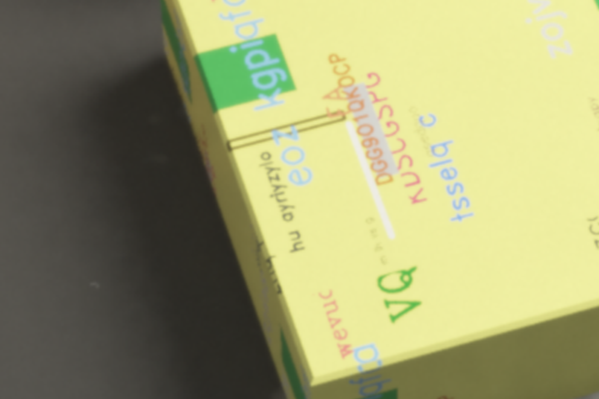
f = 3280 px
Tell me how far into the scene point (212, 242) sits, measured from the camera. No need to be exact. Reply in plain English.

Somewhere near 21 inches.

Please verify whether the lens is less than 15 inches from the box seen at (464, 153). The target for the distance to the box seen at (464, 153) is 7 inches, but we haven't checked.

No.

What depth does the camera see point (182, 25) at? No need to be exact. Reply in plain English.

It's about 20 inches away.

